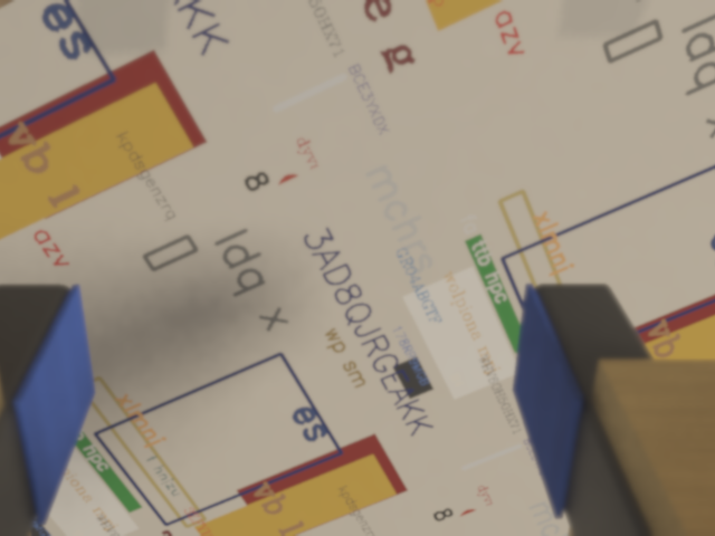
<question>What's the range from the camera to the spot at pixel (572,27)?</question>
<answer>~163 mm</answer>
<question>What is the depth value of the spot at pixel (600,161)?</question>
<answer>~176 mm</answer>
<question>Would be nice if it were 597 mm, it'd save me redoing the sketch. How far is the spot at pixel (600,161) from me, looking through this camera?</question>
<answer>~176 mm</answer>
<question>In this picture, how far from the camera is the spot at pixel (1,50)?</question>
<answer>~157 mm</answer>
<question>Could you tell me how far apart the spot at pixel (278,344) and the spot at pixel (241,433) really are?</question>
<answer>~26 mm</answer>
